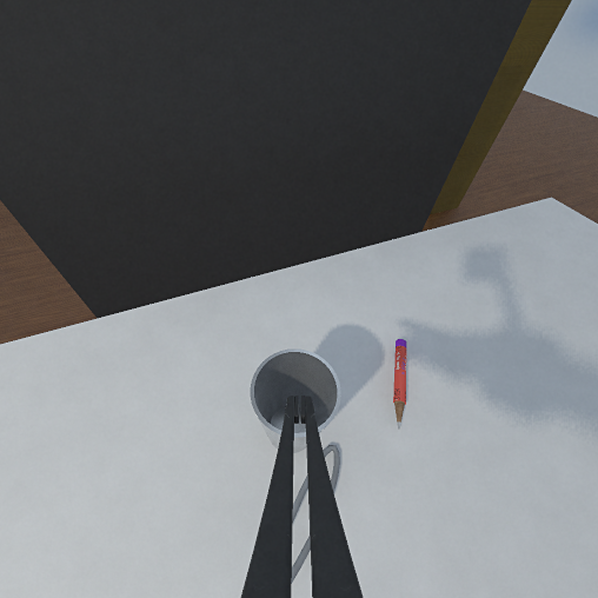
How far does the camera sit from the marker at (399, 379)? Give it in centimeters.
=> 33.9
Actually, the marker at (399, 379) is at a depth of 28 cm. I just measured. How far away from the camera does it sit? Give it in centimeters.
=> 28
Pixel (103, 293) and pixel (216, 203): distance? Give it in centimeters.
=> 29.3
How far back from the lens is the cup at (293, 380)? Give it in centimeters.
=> 23.4
